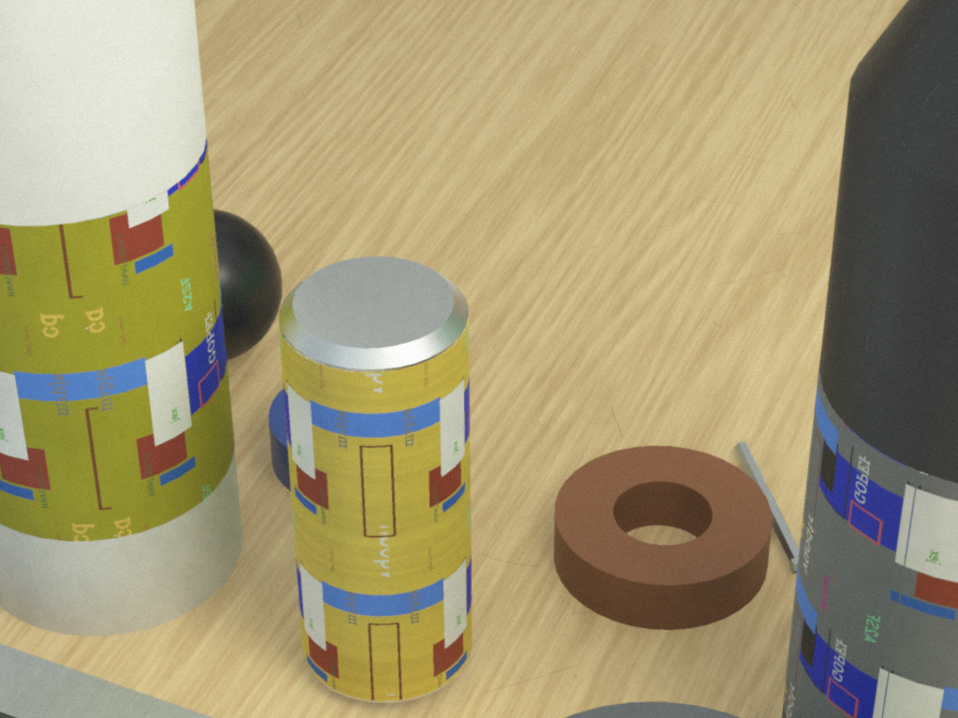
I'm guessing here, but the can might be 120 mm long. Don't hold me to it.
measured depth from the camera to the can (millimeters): 627
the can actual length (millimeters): 138
